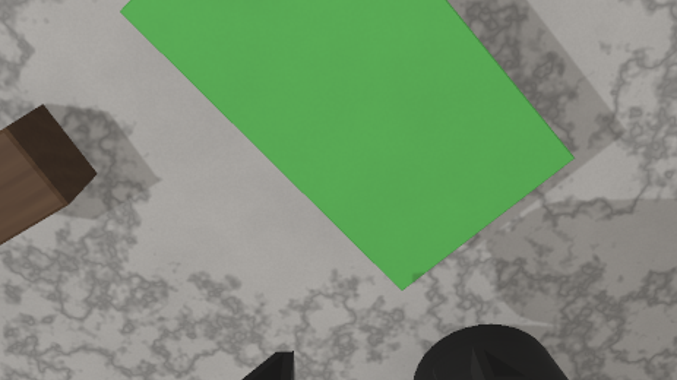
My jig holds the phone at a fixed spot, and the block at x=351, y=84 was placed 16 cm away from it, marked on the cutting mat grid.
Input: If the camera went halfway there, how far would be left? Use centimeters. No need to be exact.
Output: 8 cm
